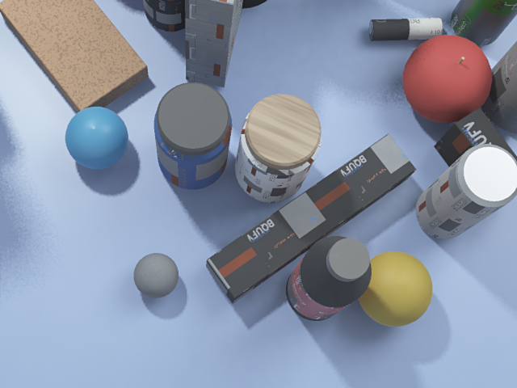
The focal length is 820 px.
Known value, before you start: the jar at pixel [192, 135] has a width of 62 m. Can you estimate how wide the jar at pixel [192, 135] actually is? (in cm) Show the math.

62 m can't be right, so I'll go by the picture.
Distance ≈ 68.2 cm
Edge pixels: (155, 136), (230, 136)
Size in the image = 230 - 155 = 75 px
True size = distance * size in the image / focal length = 68.2 * 75 / 820 = 6.2 cm
